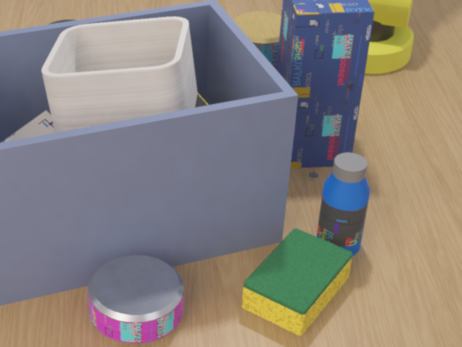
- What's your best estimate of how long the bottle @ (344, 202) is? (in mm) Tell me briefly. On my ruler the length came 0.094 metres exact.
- Along its longest axis, the bottle @ (344, 202) measures 94 mm.
